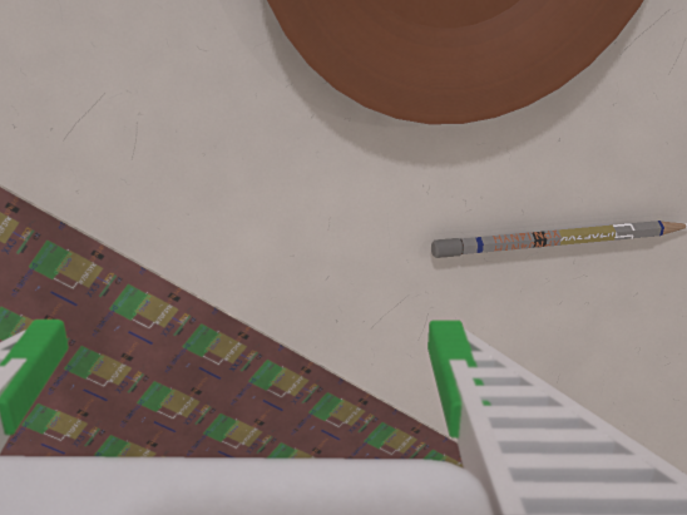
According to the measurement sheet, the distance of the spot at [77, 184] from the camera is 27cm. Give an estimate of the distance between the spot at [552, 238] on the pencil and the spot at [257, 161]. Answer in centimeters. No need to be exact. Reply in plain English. I get 14cm.
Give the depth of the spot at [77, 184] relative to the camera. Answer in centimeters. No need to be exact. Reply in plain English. I'll go with the given 27cm.
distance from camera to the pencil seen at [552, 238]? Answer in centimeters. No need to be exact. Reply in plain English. Depth: 32cm.
